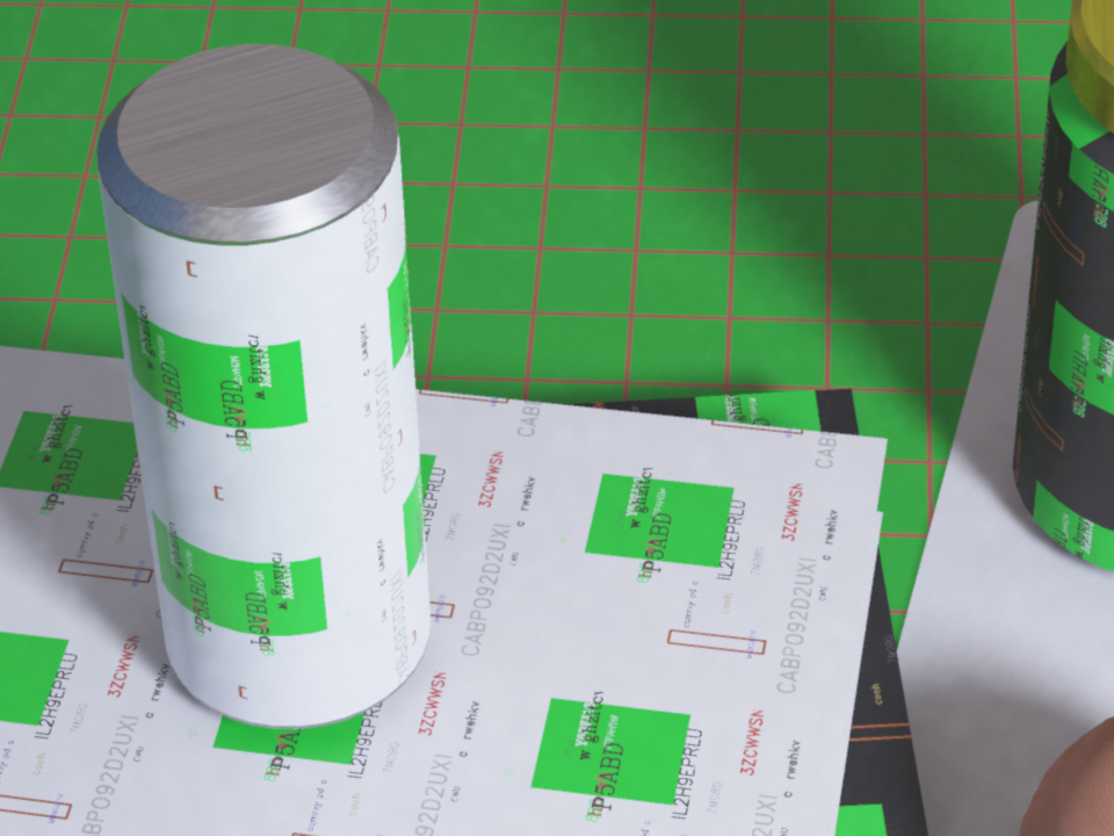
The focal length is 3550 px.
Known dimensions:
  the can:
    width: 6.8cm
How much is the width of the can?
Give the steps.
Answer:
Actual size ≈ 6.8 cm (as stated)
Answer: 6.8 cm
